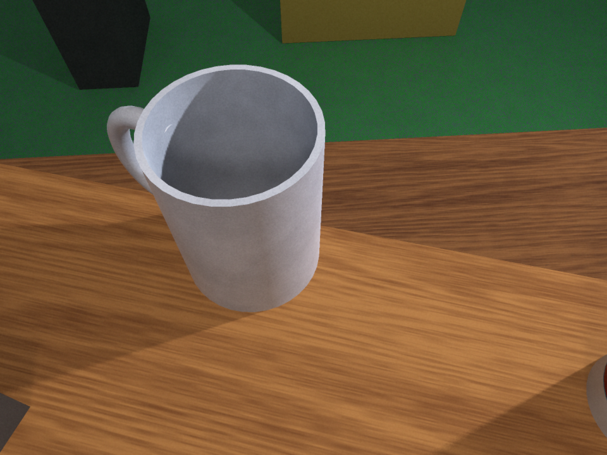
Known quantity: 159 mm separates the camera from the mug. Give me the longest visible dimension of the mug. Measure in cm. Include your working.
Distance from the camera ≈ 15.9 cm (as stated)
Edge pixels: (184, 76), (309, 280)
Size in the image = sqrt((309 - 184)^2 + (280 - 76)^2) = 239 px
Focal length ≈ 470 px
Physical size = distance from the camera * size in the image / focal length = 15.9 * 239 / 470 = 8.1 cm
